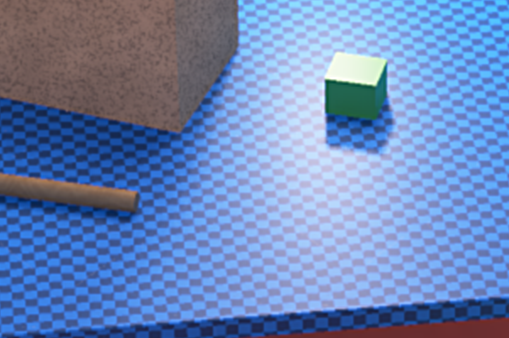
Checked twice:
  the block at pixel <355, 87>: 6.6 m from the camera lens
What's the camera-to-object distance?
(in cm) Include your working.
Distance from the camera ≈ 660.0 cm (as stated)
No estimate is needed, so the answer is 660.0 cm.
